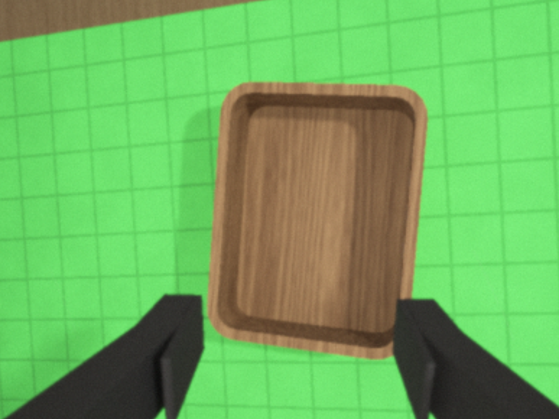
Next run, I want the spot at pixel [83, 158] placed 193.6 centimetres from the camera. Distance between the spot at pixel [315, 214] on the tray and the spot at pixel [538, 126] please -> 17.5 centimetres
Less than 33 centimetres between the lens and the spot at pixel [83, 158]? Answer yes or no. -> No
